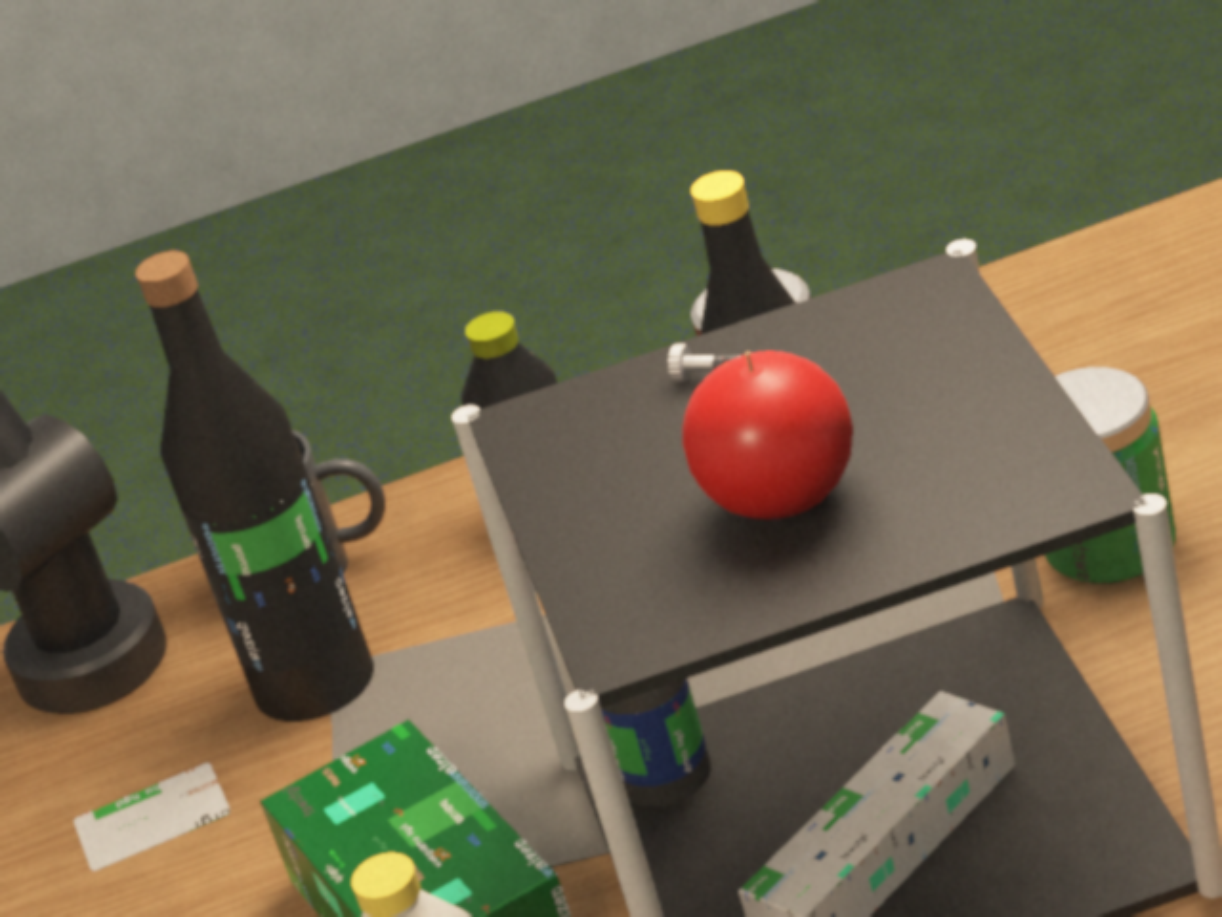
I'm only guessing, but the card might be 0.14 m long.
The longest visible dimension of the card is 0.08 m.
